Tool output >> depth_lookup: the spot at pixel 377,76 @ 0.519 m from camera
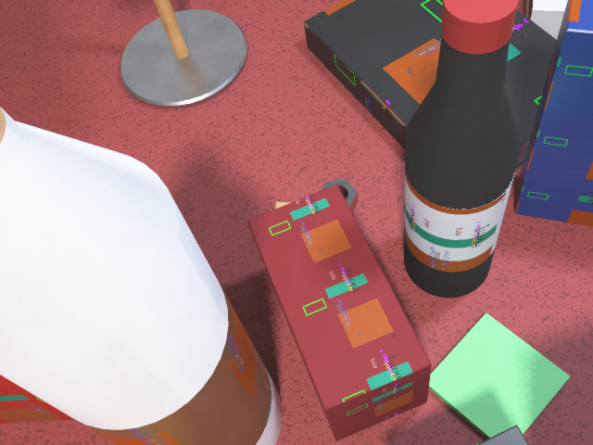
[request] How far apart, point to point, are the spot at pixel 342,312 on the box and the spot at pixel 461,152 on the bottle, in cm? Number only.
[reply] 11.5
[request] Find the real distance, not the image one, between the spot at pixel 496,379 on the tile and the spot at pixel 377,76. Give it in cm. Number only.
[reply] 24.8
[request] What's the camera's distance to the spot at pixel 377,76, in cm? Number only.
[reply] 51.9
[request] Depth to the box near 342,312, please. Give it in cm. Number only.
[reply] 37.2
